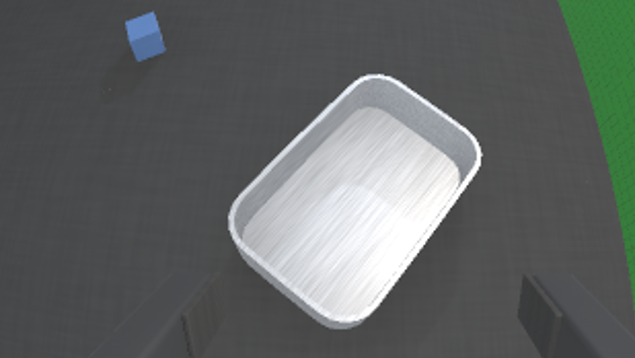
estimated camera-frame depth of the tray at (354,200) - 34 cm
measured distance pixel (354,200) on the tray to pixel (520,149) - 16.3 cm
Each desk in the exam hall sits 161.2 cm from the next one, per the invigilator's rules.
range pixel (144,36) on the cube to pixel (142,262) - 20.1 cm
